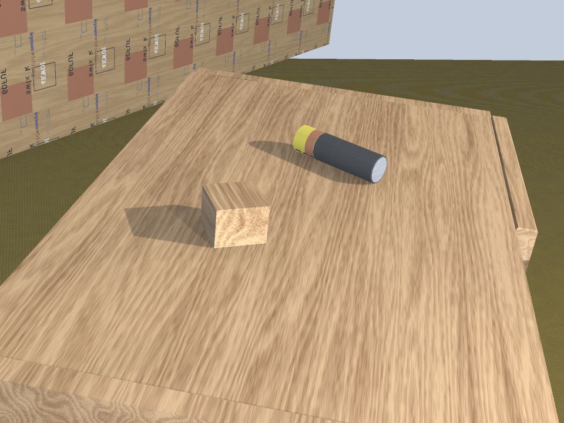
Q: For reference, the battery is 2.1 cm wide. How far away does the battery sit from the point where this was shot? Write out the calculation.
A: Real span = 2.1 cm, as given
Endpoints: (334, 166), (345, 140)
Span in pixels = √((345 − 334)² + (166 − 140)²) = 28 px
Focal length ≈ 760 px
Depth = focal length × real span / span in pixels = 760 × 2.1 / 28 = 57.0 cm
